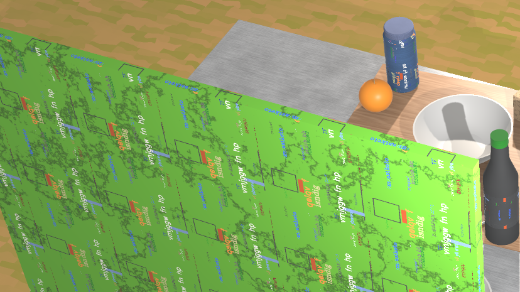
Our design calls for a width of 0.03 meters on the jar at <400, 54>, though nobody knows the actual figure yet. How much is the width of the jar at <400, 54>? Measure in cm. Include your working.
Depth ≈ 289.7 cm
Opposite edges: (385, 56), (416, 53)
Size in the image = √((416 − 385)² + (56 − 53)²) = 31 px
Focal length ≈ 1520 px
Physical size = depth × size in the image / focal length = 289.7 × 31 / 1520 = 5.9 cm
